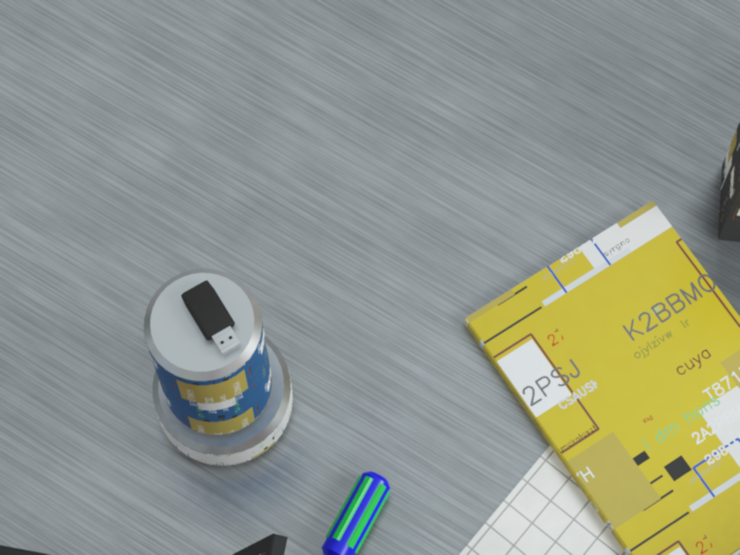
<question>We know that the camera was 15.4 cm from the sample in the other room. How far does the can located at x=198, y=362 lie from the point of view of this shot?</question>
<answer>about 114.6 cm</answer>
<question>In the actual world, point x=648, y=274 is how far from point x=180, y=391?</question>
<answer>about 32.4 cm</answer>
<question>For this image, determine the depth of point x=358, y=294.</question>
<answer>about 132.5 cm</answer>
